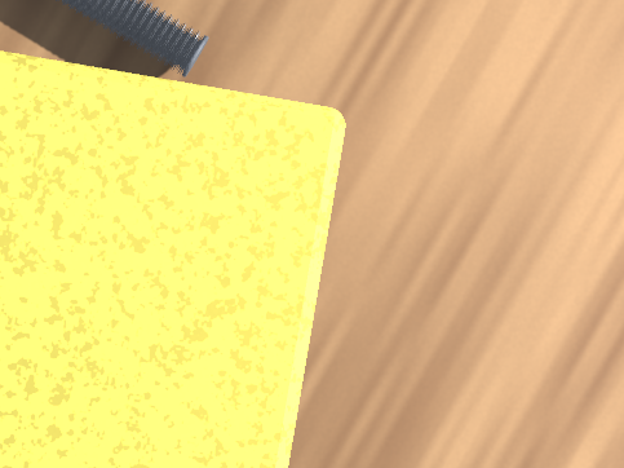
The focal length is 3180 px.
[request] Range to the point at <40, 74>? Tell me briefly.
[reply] Depth: 0.478m.
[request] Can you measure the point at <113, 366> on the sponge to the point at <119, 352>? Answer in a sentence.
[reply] My estimate is 0.002m.
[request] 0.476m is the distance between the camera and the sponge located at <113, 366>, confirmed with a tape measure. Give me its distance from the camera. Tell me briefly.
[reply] Using the given value, 0.476m.
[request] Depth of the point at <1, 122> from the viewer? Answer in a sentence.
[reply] That's 0.477m.
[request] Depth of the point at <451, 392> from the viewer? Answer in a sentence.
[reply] It's 0.52m away.
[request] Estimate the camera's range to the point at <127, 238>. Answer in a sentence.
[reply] The camera is 0.477m from the point at <127, 238>.
